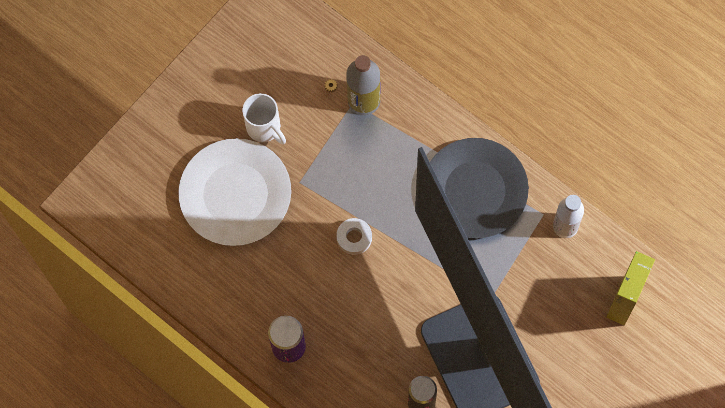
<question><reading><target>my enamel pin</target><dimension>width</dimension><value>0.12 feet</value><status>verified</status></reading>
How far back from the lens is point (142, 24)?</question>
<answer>That's 14.6 feet.</answer>
